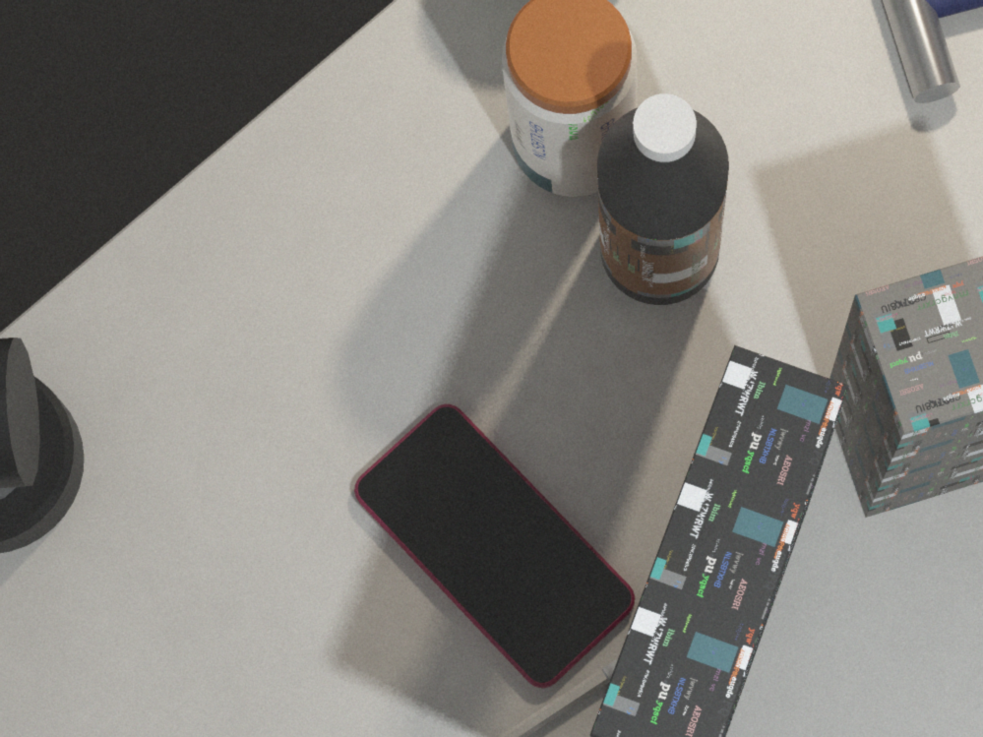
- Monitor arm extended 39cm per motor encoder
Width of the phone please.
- 7.4cm
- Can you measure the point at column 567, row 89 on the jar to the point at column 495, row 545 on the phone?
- 25.3cm
